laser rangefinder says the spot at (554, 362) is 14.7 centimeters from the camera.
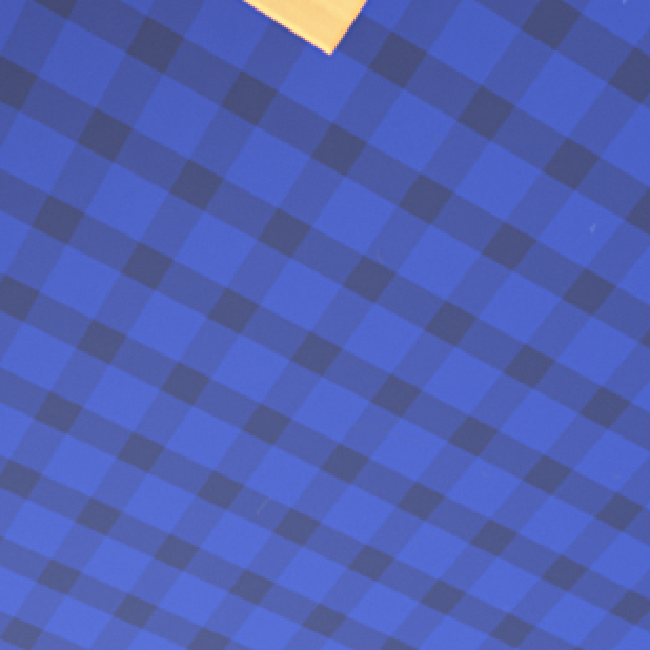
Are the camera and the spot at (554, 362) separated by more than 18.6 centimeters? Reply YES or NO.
NO
